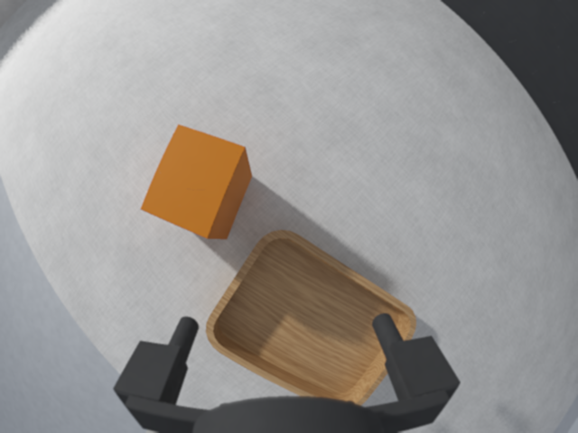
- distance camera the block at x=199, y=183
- Its depth is about 18 centimeters.
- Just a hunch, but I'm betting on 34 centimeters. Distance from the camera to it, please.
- I'd estimate 18 centimeters.
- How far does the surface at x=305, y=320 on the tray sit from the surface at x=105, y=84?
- About 41 centimeters apart.
